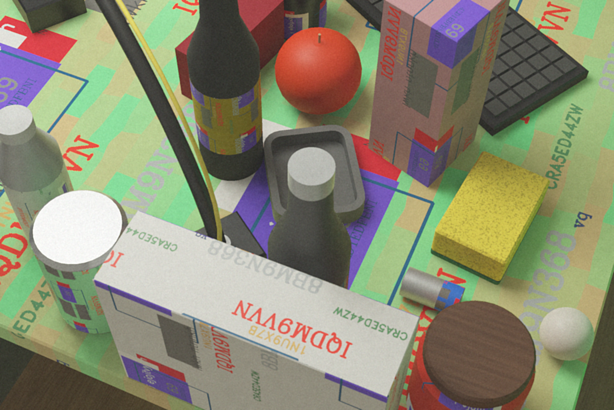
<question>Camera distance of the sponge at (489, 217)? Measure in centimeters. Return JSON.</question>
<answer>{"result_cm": 78.8}</answer>
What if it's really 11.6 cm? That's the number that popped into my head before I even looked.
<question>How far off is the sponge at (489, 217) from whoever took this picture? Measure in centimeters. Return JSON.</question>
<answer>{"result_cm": 78.8}</answer>
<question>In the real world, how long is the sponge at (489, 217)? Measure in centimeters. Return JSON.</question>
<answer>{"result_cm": 10.6}</answer>
